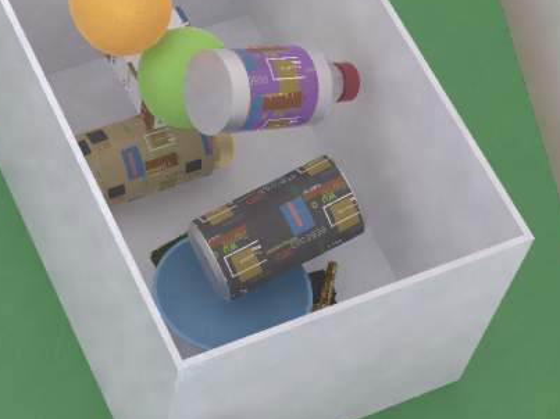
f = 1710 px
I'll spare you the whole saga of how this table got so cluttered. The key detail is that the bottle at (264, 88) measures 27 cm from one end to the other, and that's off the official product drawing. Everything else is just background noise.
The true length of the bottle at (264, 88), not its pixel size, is 27 cm.
